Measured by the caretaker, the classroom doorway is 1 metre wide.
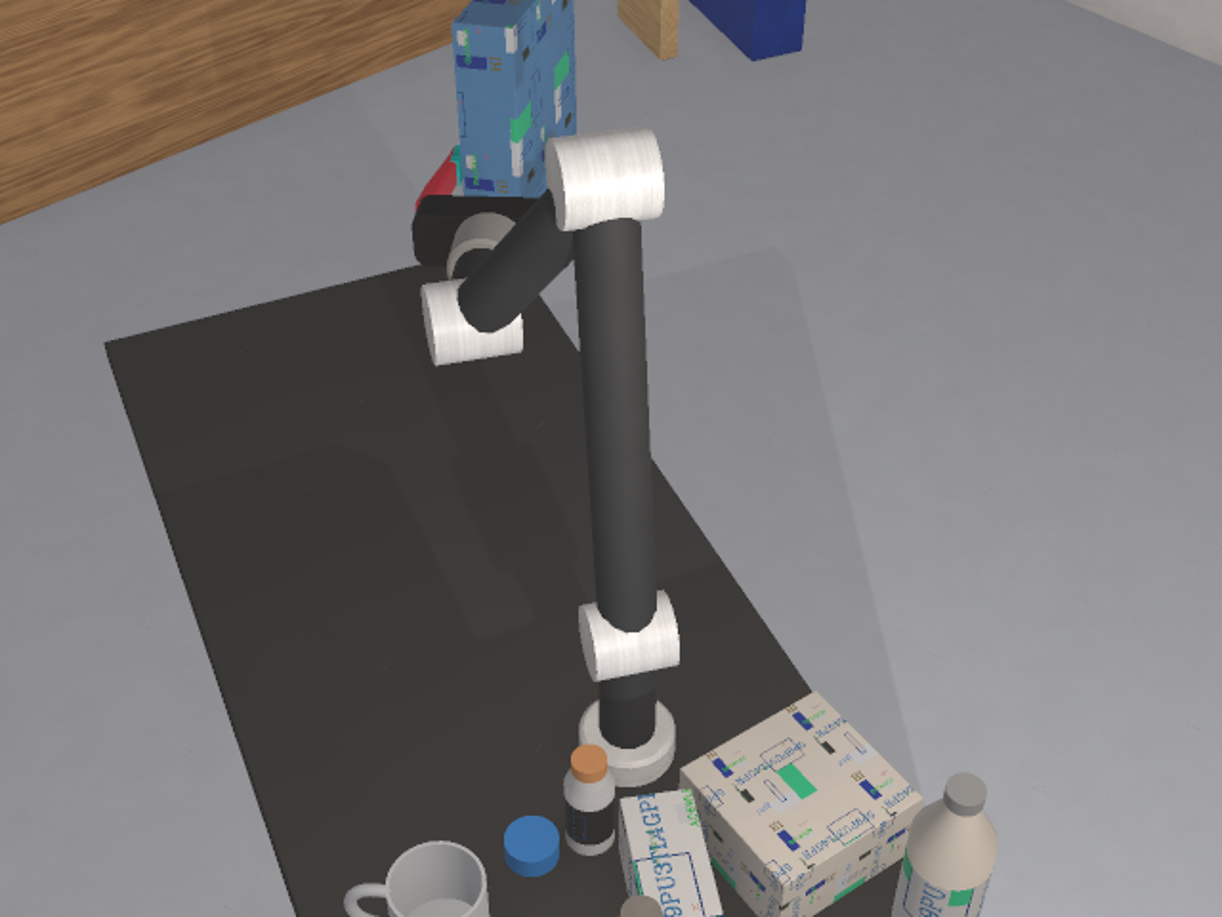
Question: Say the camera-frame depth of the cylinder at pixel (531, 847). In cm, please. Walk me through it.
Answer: Real span ≈ 4.5 cm
Edges: (505, 846), (558, 846)
Span in pixels = 558 − 505 = 53 px
Focal length ≈ 1610 px
Depth = focal length × real span ÷ span in pixels = 1610 × 4.5 ÷ 53 = 136.7 cm
